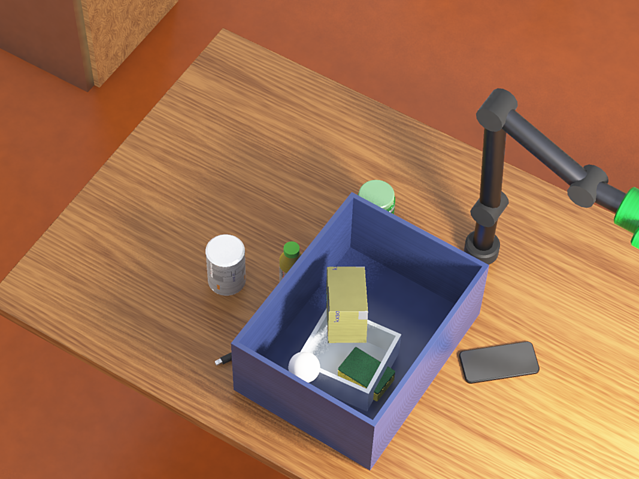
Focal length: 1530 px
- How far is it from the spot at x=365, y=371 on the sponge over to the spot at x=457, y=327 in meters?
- Roughly 0.19 m
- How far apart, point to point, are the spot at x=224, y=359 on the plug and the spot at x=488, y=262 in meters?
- Roughly 0.56 m
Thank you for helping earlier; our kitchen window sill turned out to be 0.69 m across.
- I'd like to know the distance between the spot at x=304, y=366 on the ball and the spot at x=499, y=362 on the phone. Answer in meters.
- Roughly 0.39 m
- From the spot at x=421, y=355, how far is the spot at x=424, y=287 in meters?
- Roughly 0.3 m
